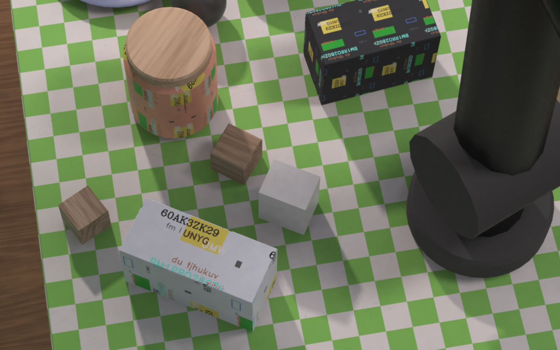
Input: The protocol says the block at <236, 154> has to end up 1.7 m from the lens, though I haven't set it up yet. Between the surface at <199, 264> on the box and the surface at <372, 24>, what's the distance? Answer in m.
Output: The 3D distance between the surface at <199, 264> on the box and the surface at <372, 24> comes to 0.3 m.
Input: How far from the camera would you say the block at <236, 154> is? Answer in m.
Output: The block at <236, 154> sits 1.5 m from the camera.
